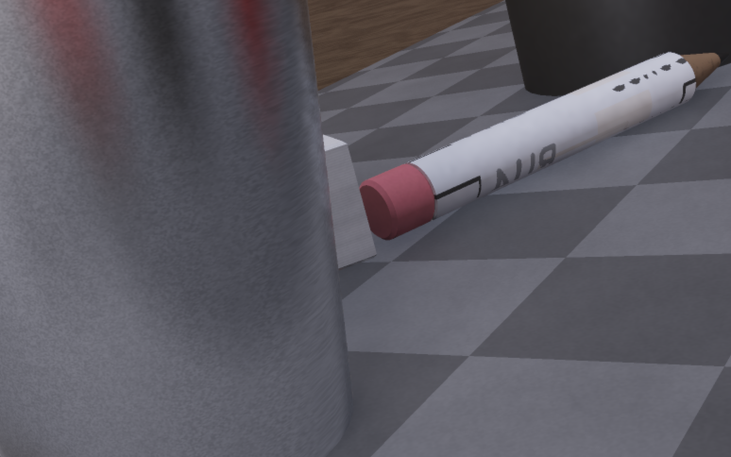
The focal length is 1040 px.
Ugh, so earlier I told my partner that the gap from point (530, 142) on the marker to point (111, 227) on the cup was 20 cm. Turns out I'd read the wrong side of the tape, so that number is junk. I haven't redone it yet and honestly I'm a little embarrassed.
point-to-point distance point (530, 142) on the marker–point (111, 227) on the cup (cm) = 15.6
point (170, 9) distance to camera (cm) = 12.4
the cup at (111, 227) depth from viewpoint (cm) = 12.9
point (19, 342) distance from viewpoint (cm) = 13.6
